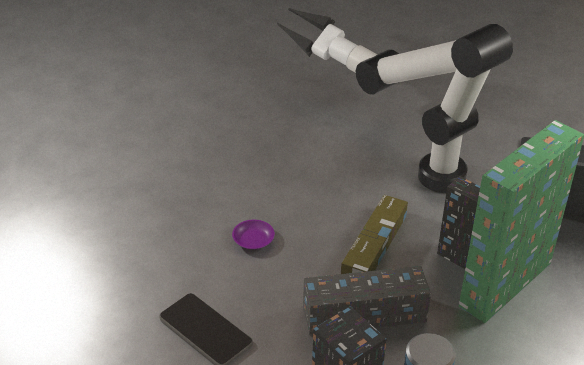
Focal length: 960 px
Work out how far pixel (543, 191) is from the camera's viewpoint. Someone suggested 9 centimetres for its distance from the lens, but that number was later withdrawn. 153 centimetres
